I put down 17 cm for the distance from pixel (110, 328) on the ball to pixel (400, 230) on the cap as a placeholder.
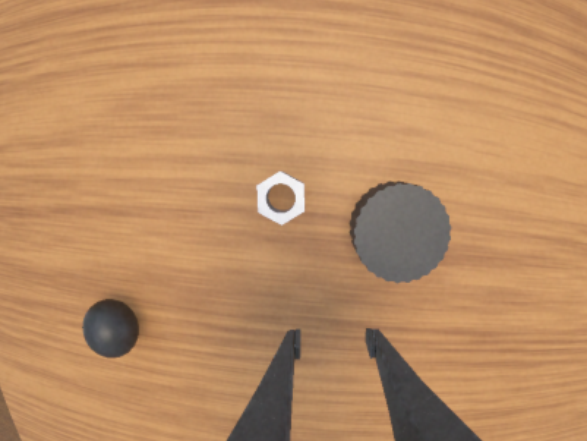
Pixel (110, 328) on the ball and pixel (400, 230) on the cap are 18 cm apart.
